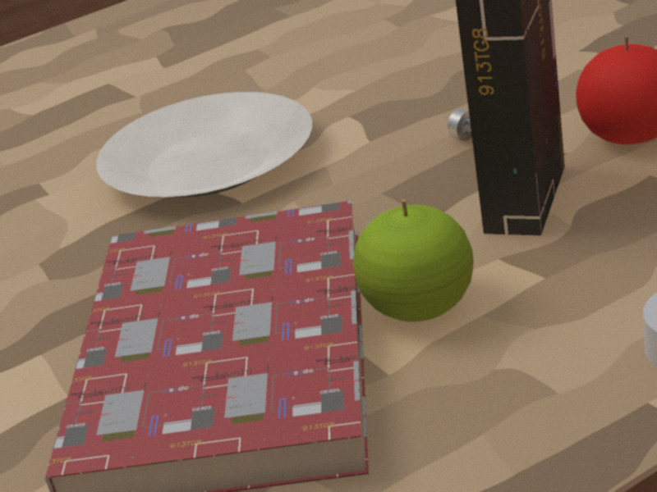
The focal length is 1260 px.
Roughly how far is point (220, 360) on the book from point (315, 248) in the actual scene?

Roughly 118 mm in a straight line.

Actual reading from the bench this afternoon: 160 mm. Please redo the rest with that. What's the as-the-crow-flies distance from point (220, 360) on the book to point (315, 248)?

According to the information above, 160 mm.

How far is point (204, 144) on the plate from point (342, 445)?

Straight line: 560 mm.

